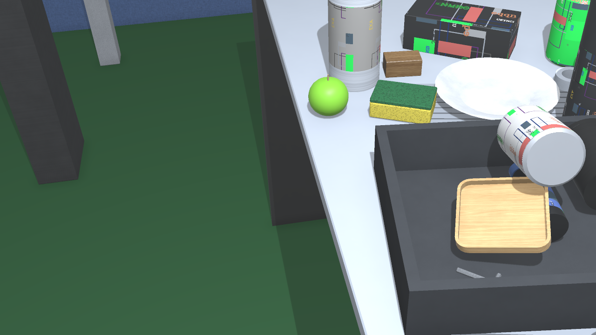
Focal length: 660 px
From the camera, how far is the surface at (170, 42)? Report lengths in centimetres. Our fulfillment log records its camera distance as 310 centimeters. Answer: 310 centimeters.
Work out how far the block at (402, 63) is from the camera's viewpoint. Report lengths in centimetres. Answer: Roughly 106 centimeters.
